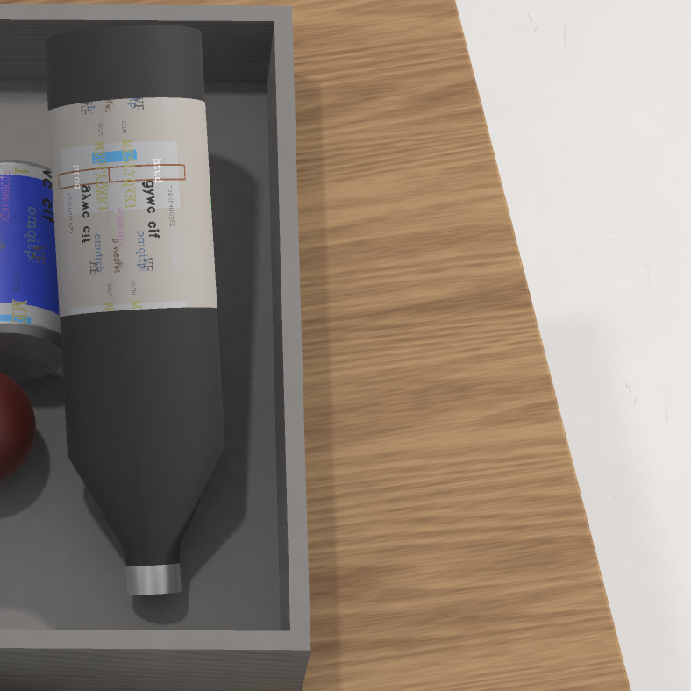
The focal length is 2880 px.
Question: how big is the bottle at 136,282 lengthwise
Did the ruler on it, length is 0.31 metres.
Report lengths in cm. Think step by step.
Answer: Actual span = 31.0 cm (given)
No estimate is needed, so the answer is 31.0 cm.
